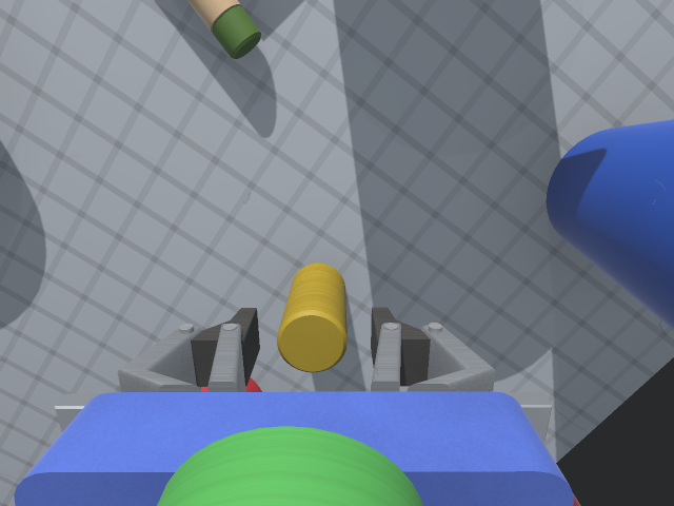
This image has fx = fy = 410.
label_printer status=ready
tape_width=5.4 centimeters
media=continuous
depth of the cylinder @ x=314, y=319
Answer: 14.1 centimeters
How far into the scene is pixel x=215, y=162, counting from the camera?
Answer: 17.5 centimeters
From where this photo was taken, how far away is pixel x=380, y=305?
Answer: 19.5 centimeters
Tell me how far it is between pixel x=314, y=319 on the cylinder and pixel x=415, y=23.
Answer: 11.8 centimeters
